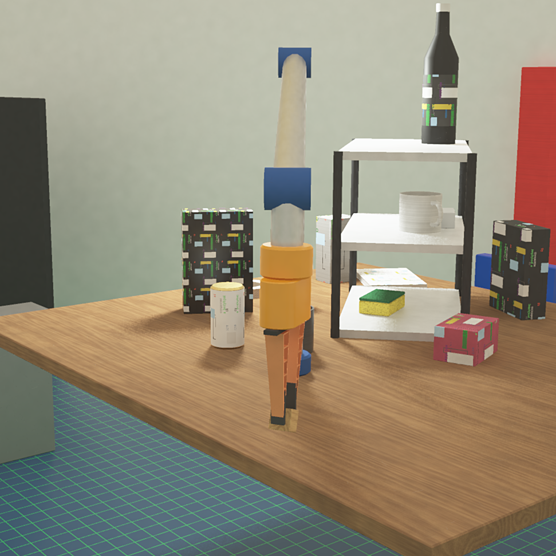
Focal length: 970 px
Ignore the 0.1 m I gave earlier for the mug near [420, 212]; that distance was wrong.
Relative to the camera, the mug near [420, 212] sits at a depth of 2.05 m.
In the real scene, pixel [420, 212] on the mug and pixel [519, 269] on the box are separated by 0.27 m, point to point.
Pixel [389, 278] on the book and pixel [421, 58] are 2.9 m apart.
